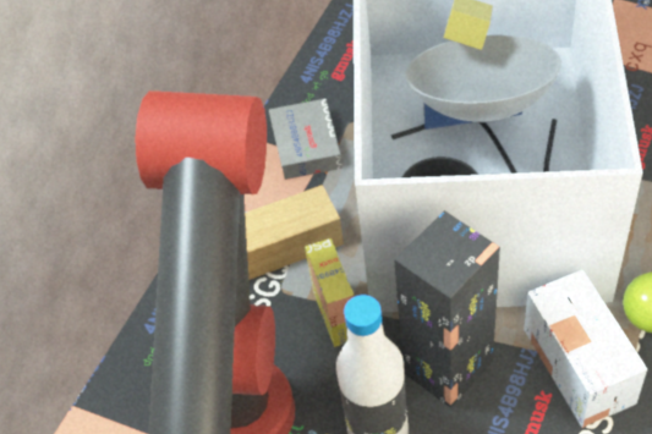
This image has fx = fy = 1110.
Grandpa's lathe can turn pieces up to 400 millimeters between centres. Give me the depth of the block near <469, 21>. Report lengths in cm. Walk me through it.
Physical size ≈ 4.2 cm
Edges: (450, 16), (487, 27)
Size in pixels = √((487 − 450)² + (27 − 16)²) = 39 px
Depth = focal length × physical size ÷ size in pixels = 1110 × 4.2 ÷ 39 = 119.5 cm
